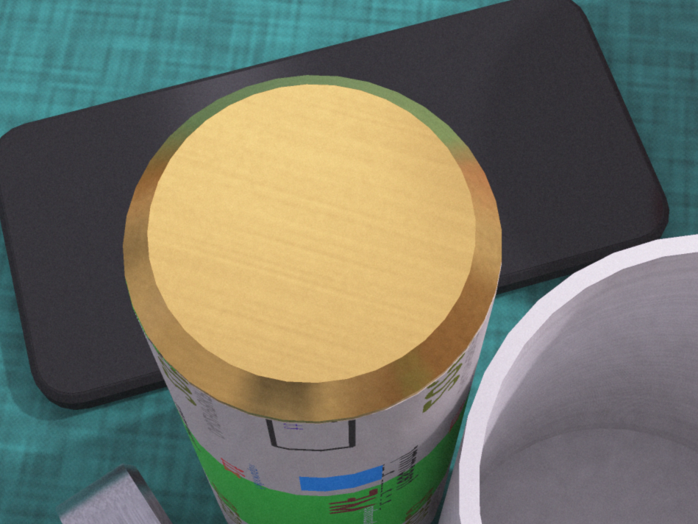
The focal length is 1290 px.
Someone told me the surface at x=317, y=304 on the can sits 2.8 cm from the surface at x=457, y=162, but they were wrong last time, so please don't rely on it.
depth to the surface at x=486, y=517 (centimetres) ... 29
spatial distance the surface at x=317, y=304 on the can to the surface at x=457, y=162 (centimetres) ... 2.9
